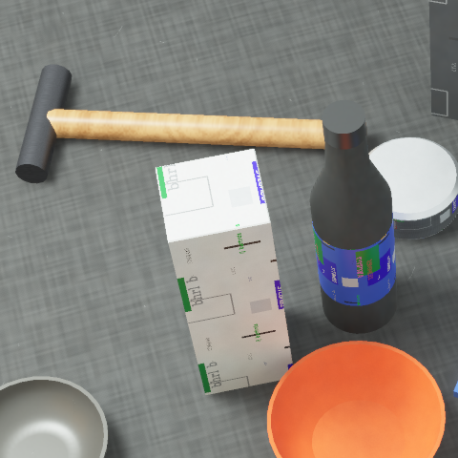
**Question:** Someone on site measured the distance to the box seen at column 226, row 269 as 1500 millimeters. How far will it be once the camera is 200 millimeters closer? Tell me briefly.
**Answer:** It works out to 1300 millimeters.

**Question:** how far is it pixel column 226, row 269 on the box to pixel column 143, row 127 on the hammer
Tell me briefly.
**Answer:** It comes to 378 millimeters.

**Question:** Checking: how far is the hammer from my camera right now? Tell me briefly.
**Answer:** Depth: 1828 millimeters.

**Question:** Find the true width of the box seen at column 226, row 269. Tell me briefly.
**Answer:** 89 millimeters wide.

